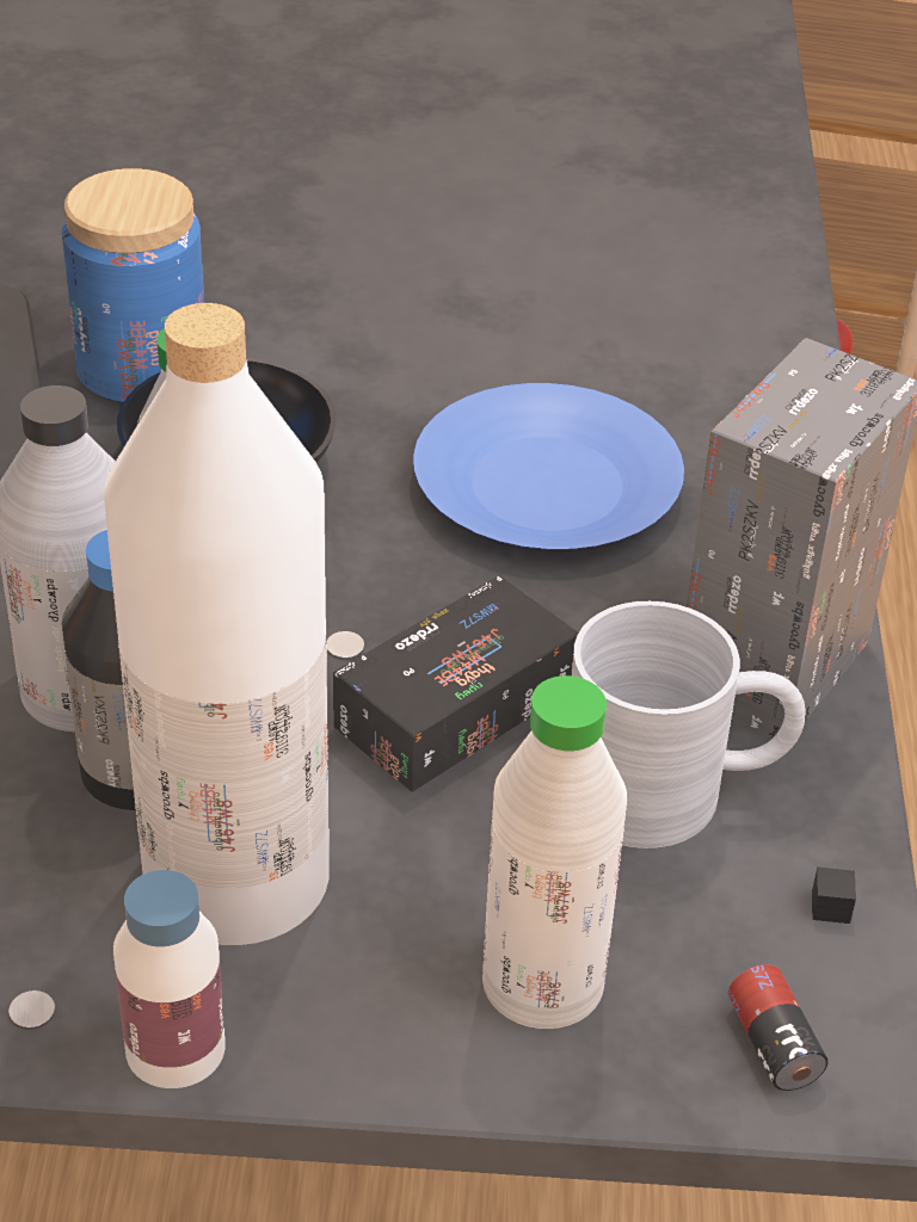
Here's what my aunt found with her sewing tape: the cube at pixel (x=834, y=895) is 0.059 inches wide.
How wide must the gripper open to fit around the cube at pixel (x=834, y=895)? I think there's been a mix-up: it looks like 0.8 inches, not 0.059 inches.
